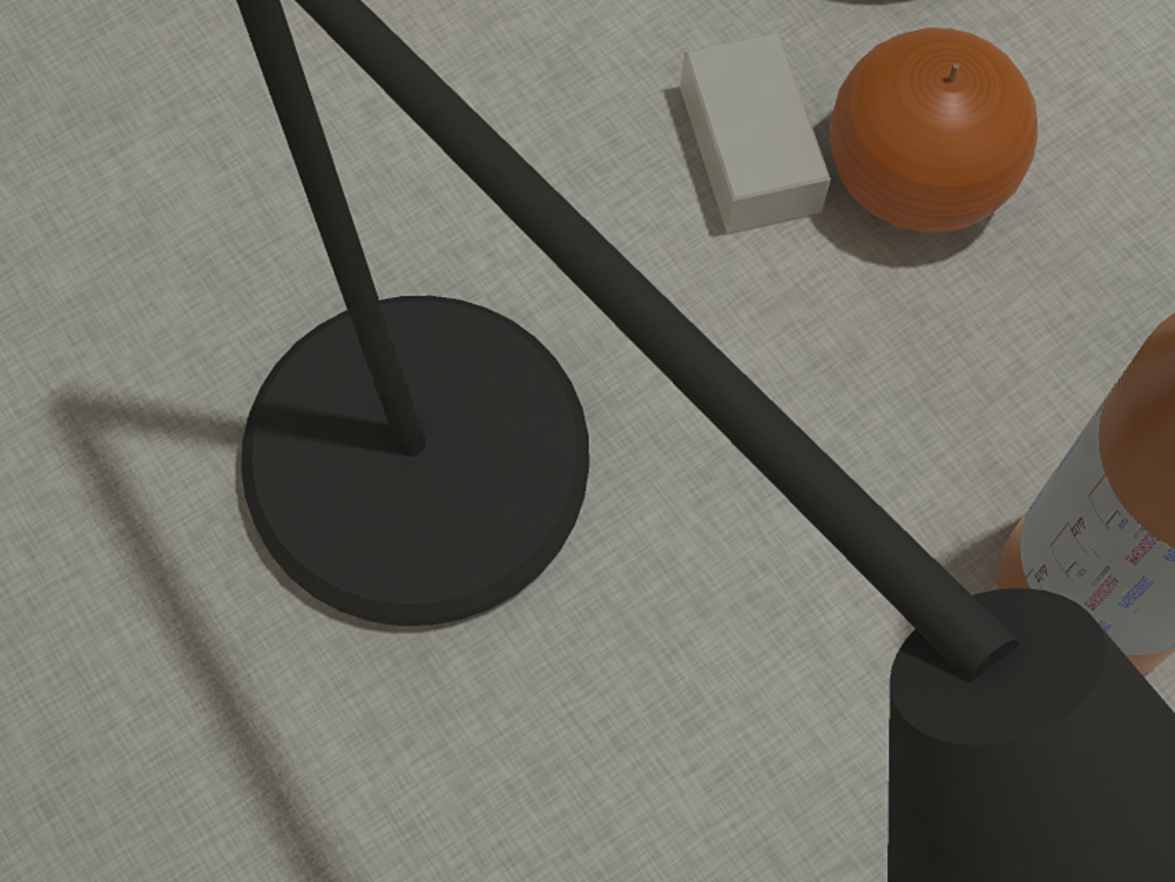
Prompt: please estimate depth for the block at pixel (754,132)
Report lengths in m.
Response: ~0.799 meters.

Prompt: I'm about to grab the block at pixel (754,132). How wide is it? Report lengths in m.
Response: ~0.047 meters.

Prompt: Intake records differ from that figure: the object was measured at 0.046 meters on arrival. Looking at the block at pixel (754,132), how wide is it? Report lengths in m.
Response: 0.046 meters.

